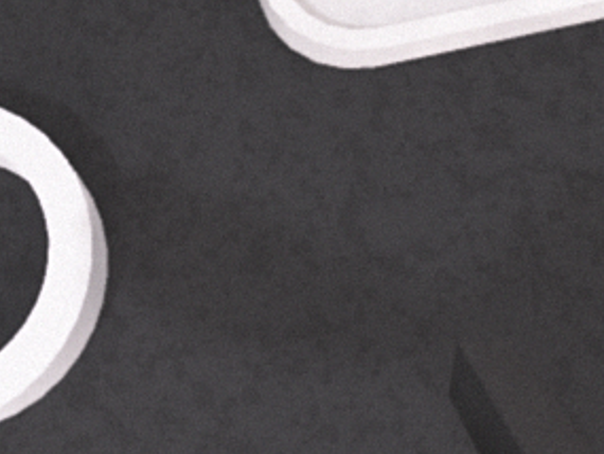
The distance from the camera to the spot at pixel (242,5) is 27cm.
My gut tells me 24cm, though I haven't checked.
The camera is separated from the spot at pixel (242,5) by 27cm.
